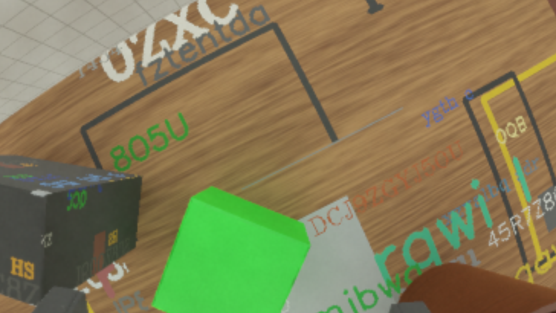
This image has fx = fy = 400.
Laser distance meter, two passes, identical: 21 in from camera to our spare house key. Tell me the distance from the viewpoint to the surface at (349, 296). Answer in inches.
Roughly 8 in.

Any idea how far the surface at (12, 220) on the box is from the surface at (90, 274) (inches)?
Roughly 2 in.

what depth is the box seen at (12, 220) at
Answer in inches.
Roughly 4 in.

